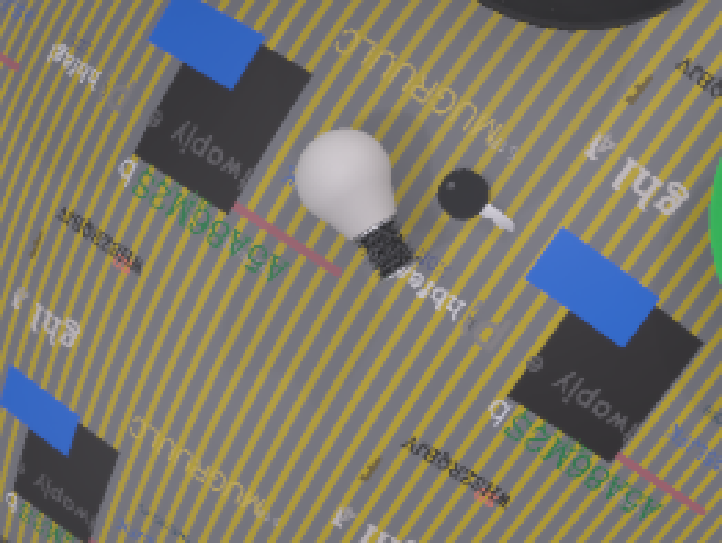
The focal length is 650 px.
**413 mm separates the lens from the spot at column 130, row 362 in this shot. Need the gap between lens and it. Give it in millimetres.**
413 mm.

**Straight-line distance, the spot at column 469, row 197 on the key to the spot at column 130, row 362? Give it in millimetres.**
238 mm.

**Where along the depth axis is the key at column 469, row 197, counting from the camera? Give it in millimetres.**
354 mm.

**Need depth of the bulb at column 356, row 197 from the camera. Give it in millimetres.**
325 mm.

